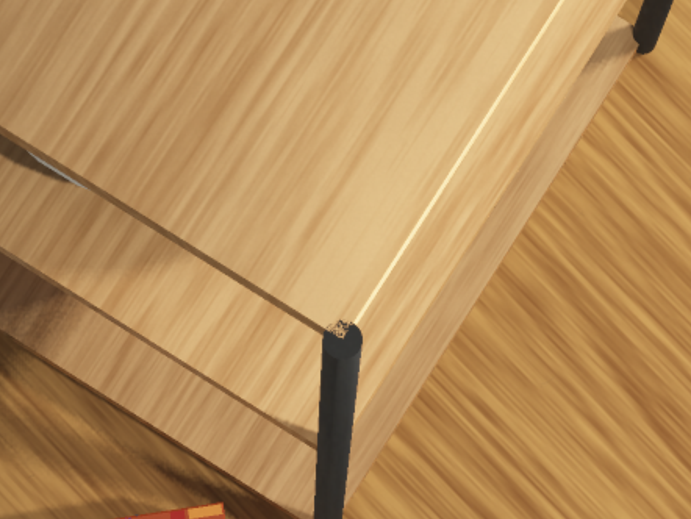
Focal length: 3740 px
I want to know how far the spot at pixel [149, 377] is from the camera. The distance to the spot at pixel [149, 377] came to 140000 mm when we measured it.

140000 mm can't be right. It looks like about 1506 mm.

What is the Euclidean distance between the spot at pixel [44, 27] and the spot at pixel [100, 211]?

about 239 mm

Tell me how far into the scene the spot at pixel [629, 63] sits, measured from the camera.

about 1547 mm

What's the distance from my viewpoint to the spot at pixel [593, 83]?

about 1531 mm

